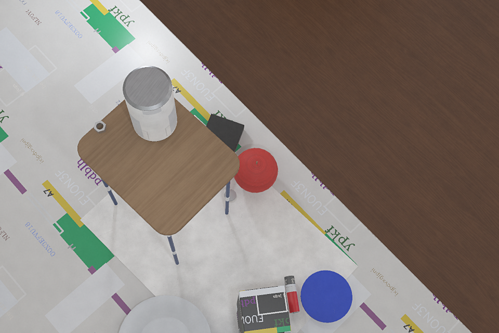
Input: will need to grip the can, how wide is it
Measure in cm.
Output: 6.4 centimeters
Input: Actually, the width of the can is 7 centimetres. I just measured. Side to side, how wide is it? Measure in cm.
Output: 7 centimeters
